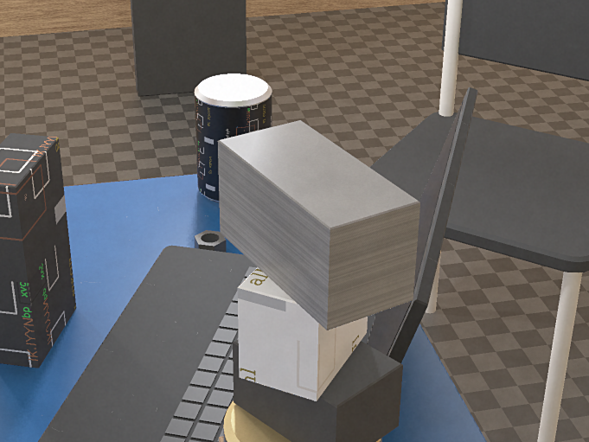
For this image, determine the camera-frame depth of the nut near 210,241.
1022 millimeters
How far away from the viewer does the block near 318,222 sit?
480 millimeters
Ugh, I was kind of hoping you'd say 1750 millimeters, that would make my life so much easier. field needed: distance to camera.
480 millimeters
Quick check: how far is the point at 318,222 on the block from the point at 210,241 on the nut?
549 millimeters
